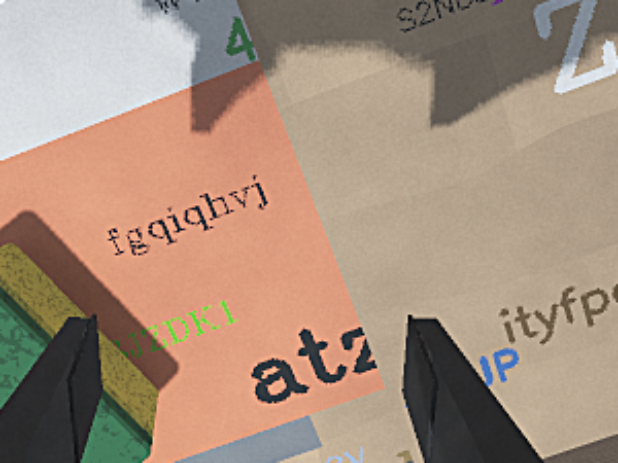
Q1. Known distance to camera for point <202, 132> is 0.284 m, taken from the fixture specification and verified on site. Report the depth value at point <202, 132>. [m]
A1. 0.284

